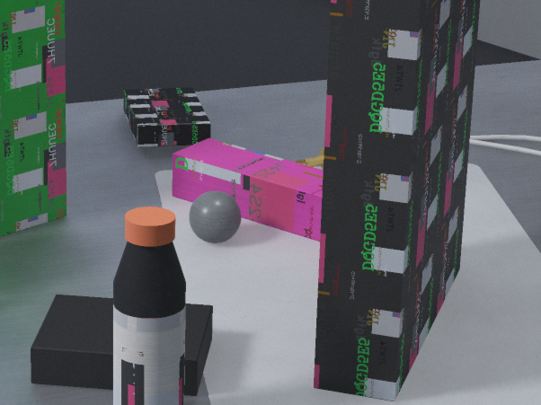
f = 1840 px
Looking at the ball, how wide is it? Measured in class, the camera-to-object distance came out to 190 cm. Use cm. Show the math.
Depth = 190.0 cm, as given
Endpoints: (189, 216), (240, 216)
Span in the image = 240 − 189 = 51 px
Actual span = depth × span in the image / focal length = 190.0 × 51 / 1840 = 5.3 cm
